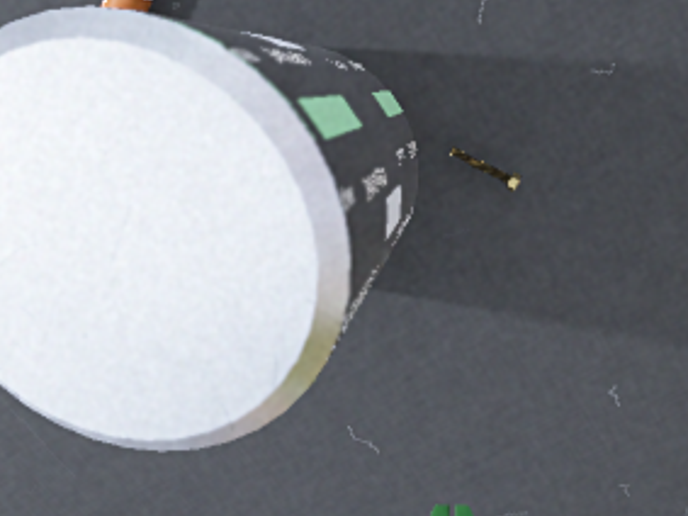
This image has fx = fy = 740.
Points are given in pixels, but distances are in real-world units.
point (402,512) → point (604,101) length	15 cm
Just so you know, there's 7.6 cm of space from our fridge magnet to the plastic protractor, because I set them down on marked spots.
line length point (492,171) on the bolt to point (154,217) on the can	12.8 cm
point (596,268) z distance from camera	22 cm
